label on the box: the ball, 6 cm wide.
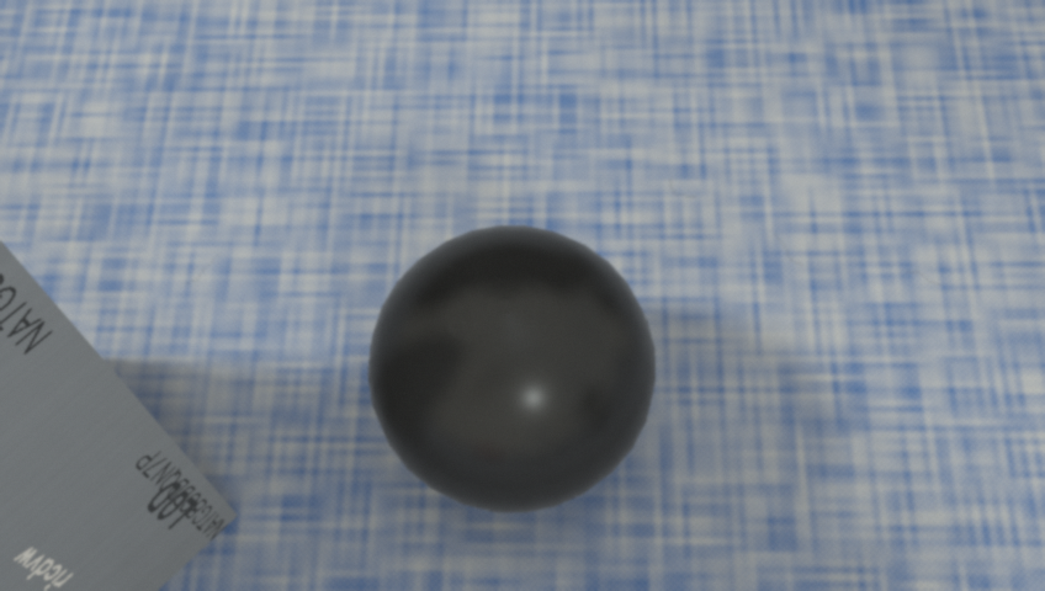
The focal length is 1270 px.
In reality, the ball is 6 cm wide.
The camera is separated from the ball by 25 cm.
